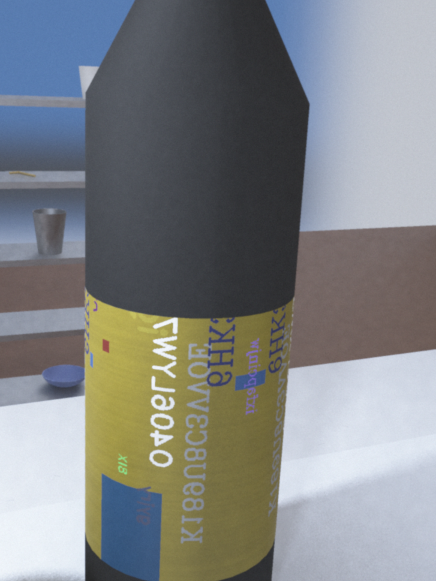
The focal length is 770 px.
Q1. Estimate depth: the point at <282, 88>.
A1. 279 mm

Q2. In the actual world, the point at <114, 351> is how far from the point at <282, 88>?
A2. 117 mm

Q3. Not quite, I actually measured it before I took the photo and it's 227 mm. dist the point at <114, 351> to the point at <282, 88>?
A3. 227 mm

